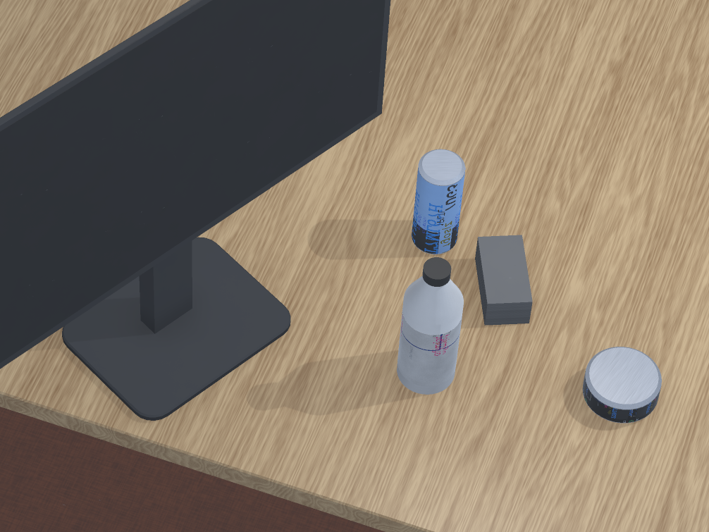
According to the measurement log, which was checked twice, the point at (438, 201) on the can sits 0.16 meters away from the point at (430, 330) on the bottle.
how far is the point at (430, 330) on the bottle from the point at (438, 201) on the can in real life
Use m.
0.16 meters

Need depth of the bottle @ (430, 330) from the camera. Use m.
around 2.41 meters

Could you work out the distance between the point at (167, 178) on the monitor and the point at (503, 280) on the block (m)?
around 0.37 meters

